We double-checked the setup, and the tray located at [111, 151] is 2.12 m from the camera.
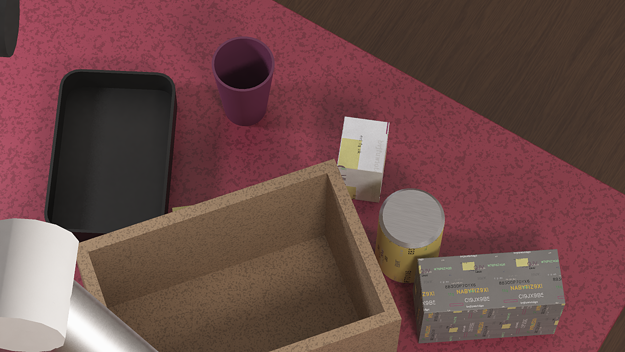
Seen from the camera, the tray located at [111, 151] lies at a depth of 2.12 m.
